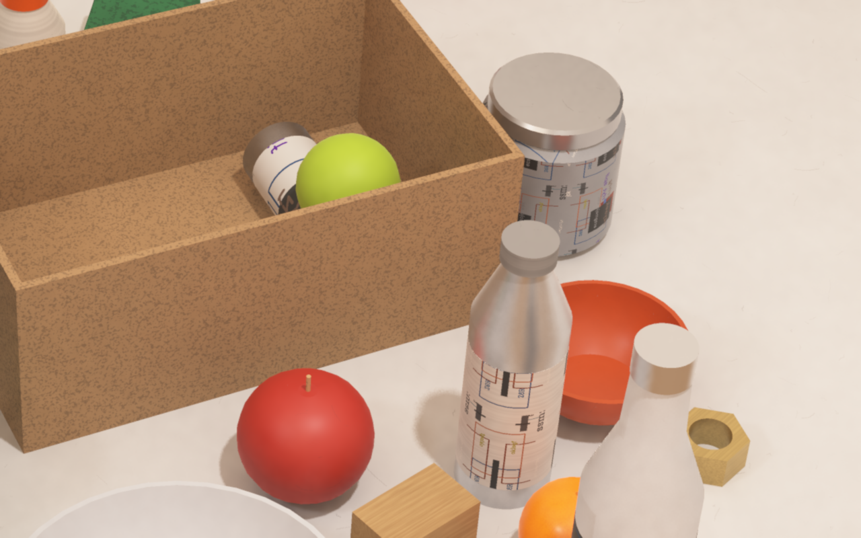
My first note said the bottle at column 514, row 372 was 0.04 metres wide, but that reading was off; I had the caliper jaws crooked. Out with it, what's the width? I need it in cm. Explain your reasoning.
Depth ≈ 138.8 cm
Edges: (465, 359), (565, 370)
Size in the image = √((565 − 465)² + (370 − 359)²) = 101 px
Focal length ≈ 2640 px
Physical size = depth × size in the image / focal length = 138.8 × 101 / 2640 = 5.3 cm
